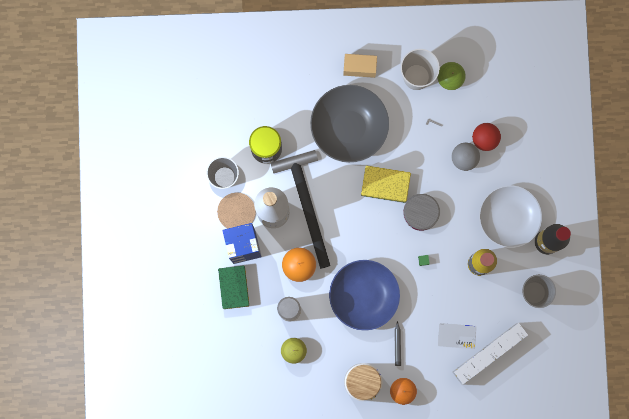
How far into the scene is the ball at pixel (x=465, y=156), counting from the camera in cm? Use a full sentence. Seen from the camera, the ball at pixel (x=465, y=156) lies at a depth of 341 centimetres.
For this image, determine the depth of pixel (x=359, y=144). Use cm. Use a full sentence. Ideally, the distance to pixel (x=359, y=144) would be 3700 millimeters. The z-distance from the camera to pixel (x=359, y=144) is 347 centimetres.
